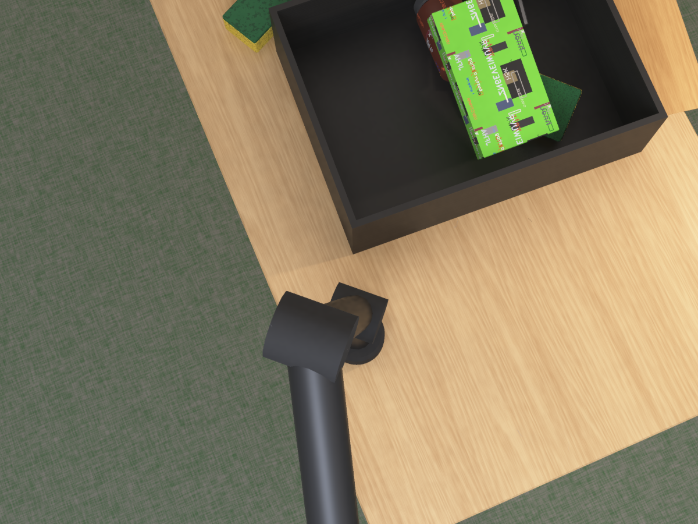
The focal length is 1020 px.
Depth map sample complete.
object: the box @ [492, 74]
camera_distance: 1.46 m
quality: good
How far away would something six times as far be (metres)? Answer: That comes to 8.76 m.
